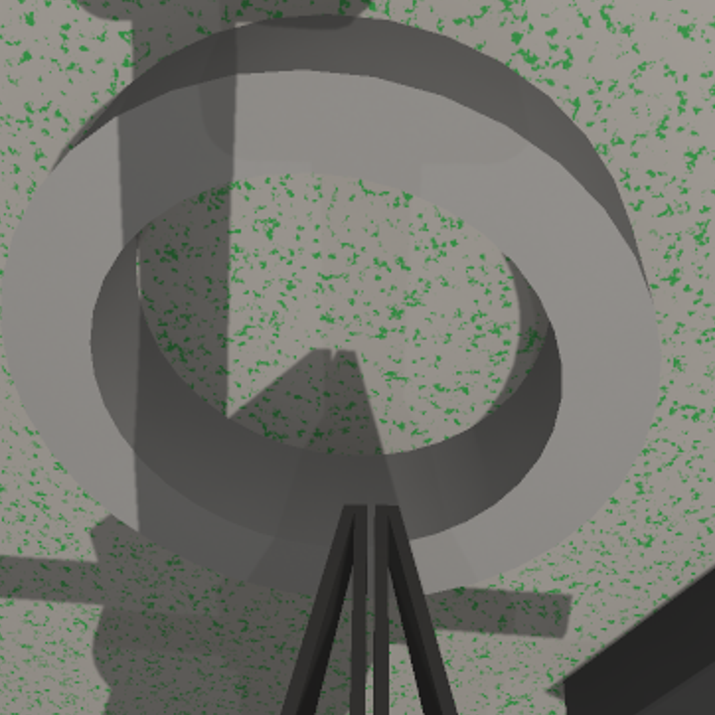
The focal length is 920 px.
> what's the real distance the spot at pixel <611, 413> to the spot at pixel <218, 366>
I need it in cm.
~7.6 centimetres
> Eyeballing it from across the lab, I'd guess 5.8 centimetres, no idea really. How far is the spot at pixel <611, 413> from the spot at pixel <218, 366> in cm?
~7.6 centimetres
